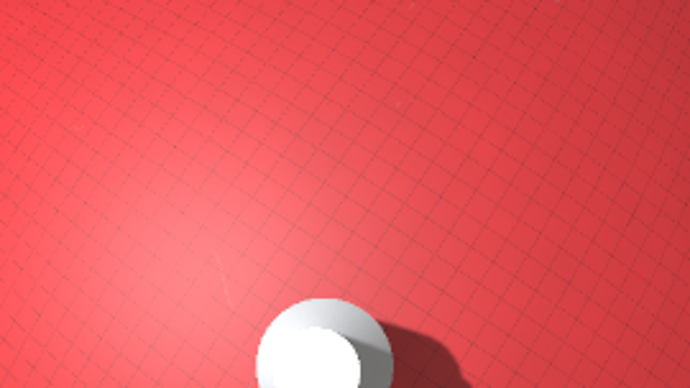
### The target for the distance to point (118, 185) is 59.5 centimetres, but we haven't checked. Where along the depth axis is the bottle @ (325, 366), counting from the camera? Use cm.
about 18 centimetres

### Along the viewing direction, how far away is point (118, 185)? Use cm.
about 32.9 centimetres

